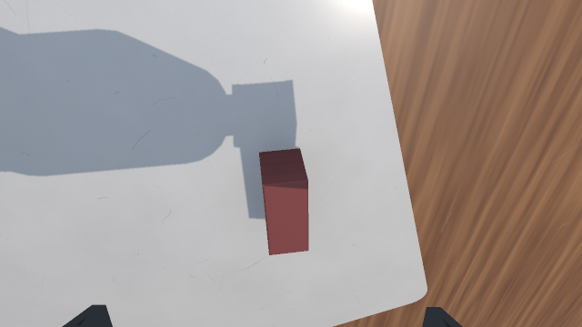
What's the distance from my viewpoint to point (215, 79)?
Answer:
173 millimetres
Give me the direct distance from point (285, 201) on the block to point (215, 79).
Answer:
63 millimetres
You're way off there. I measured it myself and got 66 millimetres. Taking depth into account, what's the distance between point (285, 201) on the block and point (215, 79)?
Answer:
66 millimetres
